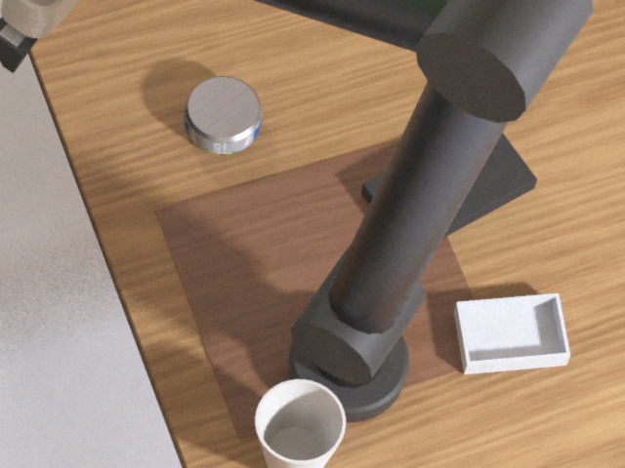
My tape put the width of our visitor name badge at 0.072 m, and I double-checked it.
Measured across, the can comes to 0.08 m.
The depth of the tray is 2.34 m.
